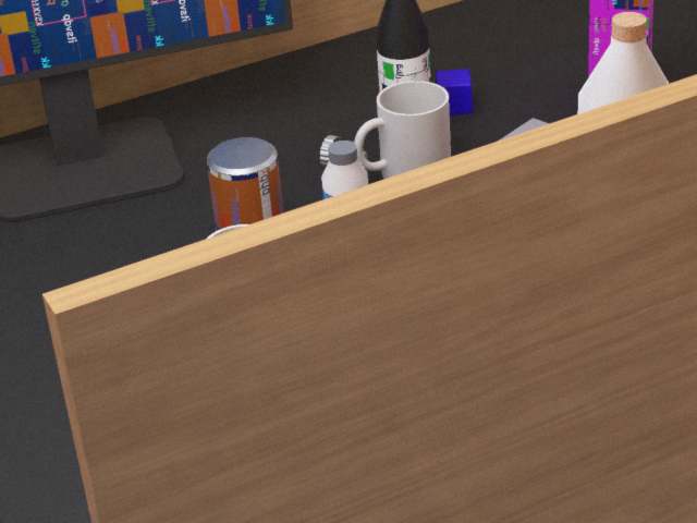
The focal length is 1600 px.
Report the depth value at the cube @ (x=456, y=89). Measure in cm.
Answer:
Roughly 191.5 centimetres.
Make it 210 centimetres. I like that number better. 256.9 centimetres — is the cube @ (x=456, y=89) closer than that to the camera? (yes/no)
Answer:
yes
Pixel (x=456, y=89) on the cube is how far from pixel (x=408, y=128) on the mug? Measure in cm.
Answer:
approx 17.8 centimetres
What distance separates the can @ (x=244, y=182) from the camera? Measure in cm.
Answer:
Around 165.2 centimetres.
